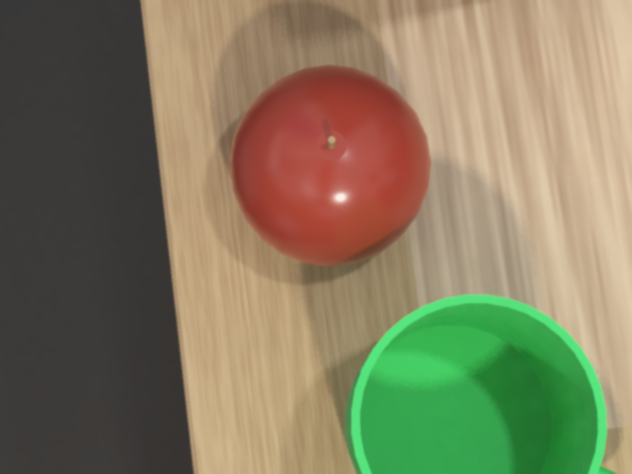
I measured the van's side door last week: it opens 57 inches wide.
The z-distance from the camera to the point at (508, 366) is 22 inches.
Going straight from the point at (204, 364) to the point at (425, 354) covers 4 inches.
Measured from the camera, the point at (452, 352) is 22 inches away.
